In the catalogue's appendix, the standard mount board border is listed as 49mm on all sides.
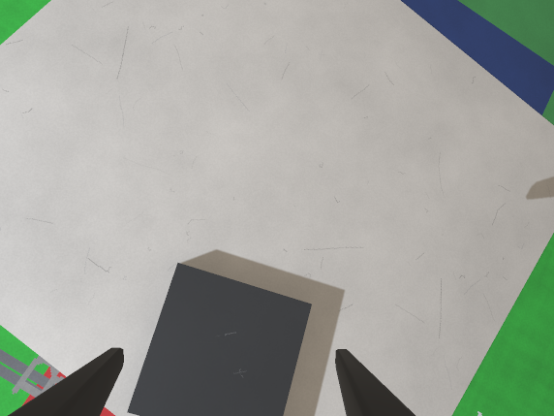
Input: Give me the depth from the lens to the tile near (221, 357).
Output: ~193mm
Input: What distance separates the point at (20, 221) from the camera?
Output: ~195mm
